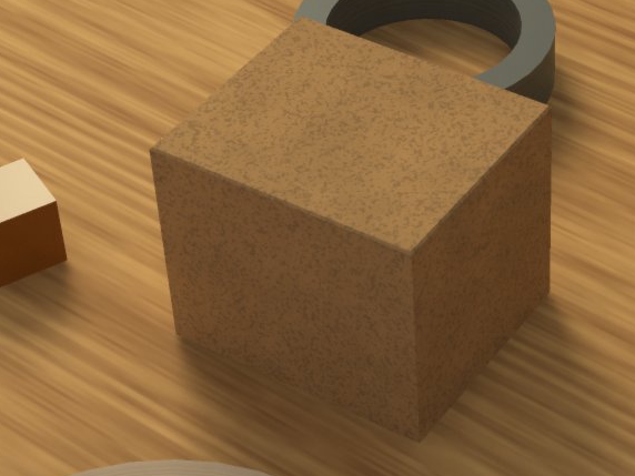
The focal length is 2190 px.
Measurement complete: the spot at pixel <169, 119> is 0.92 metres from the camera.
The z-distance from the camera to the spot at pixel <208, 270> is 0.784 metres.
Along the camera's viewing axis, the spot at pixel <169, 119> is 0.92 metres out.
